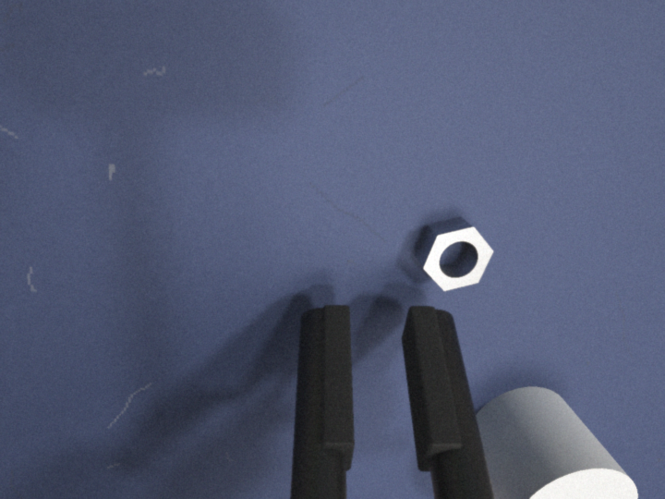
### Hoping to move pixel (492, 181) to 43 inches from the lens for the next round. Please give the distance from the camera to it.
Approx. 5.5 inches

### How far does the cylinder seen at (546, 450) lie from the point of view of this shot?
Approx. 5.9 inches

